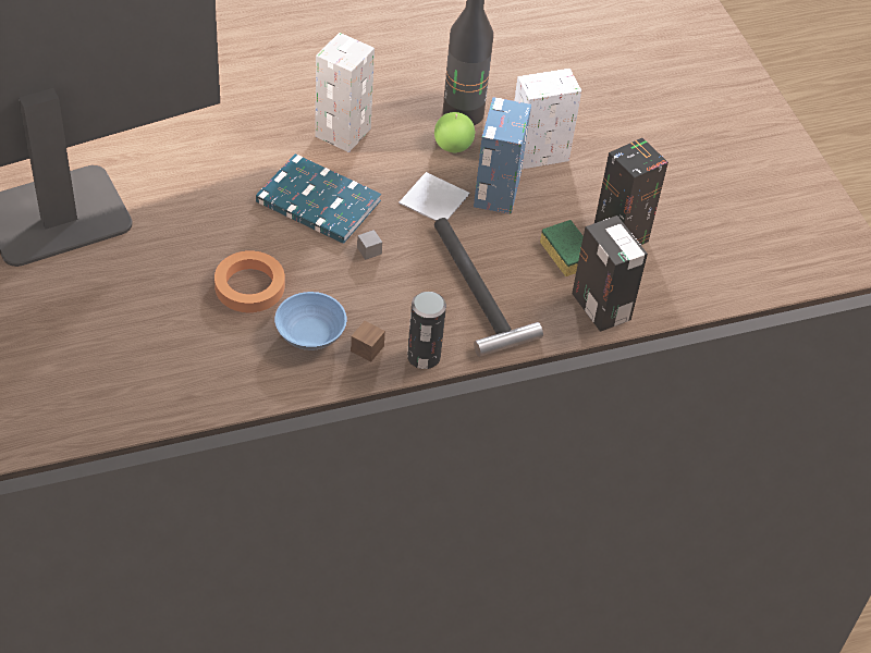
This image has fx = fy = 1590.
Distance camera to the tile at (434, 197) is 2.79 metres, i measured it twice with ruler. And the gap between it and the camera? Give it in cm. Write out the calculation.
Distance ≈ 279.0 cm (from the question)
There's nothing to calculate: the depth is 279.0 cm.
